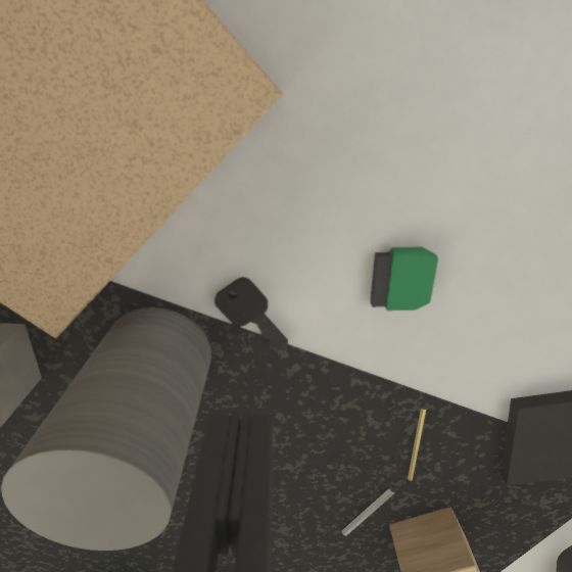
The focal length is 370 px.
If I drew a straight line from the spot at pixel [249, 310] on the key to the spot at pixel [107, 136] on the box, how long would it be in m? 0.09 metres.
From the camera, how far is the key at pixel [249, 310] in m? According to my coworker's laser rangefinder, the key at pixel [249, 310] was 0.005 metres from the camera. Roughly 0.18 metres. The 0.005 metres figure must have the wrong number or unit.
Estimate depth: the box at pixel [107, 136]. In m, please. 0.12 metres.
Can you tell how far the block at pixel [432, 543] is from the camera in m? 0.24 metres.
